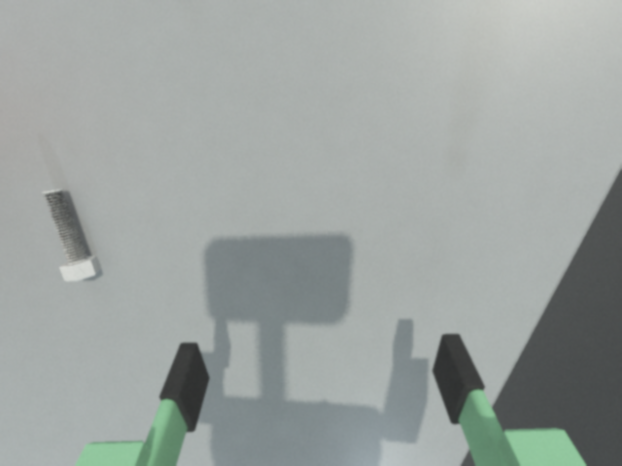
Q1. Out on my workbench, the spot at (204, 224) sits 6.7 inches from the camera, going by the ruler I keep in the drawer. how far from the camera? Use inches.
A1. From what you told me, 6.7 inches.

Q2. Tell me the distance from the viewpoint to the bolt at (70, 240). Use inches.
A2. 7.2 inches from the camera.

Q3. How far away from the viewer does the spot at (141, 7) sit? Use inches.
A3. The depth is 5.7 inches.

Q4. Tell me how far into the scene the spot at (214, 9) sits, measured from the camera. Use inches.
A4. Depth: 5.4 inches.

